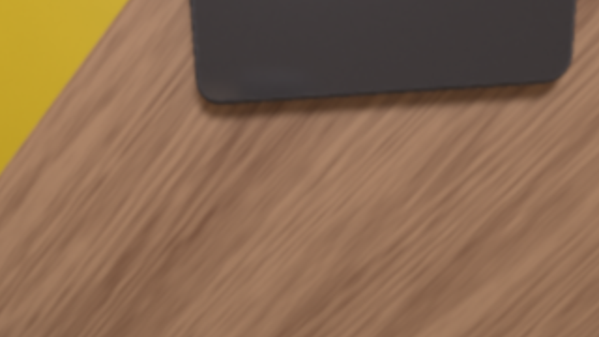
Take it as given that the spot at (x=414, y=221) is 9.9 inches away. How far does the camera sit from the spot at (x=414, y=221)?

The depth is 9.9 inches.

